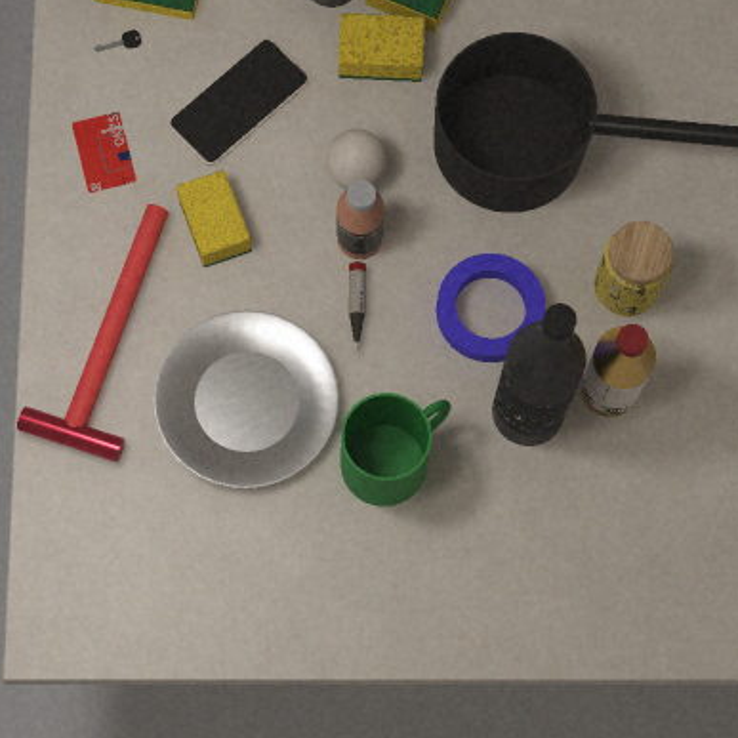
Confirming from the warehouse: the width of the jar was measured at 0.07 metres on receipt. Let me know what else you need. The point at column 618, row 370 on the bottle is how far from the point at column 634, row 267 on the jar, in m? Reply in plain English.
0.12 metres
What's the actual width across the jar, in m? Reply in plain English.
0.07 metres wide.
